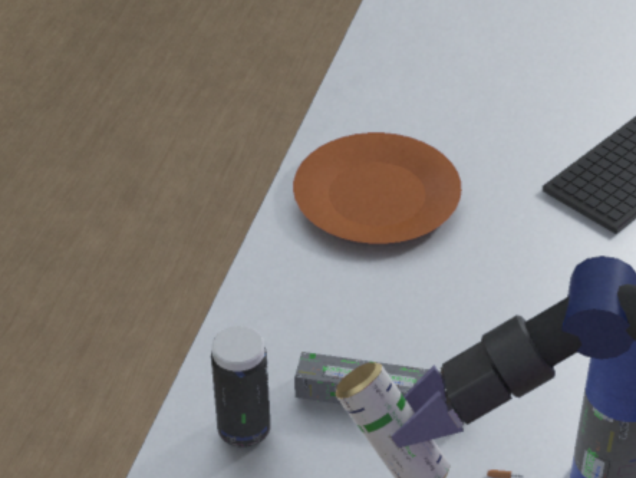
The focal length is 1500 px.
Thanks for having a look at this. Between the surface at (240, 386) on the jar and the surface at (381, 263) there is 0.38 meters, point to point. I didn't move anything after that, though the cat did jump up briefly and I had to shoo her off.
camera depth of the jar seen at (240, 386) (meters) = 1.7
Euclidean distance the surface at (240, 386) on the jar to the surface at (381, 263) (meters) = 0.38
